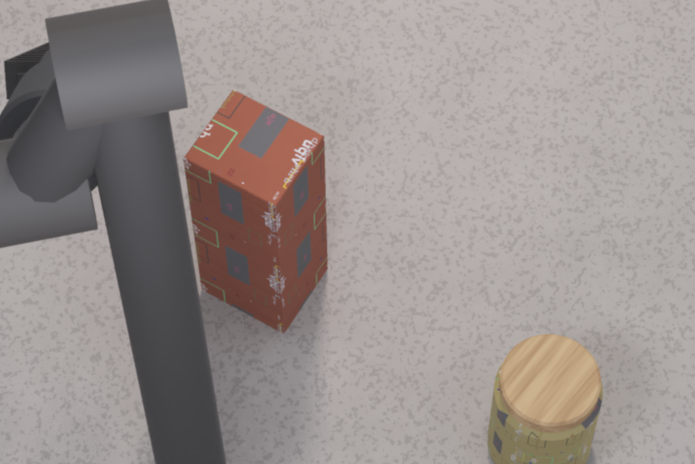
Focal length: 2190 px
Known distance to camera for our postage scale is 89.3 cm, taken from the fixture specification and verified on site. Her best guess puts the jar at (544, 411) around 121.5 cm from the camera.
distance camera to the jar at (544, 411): 151.1 cm
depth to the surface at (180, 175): 173.6 cm
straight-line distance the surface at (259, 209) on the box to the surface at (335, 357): 19.3 cm
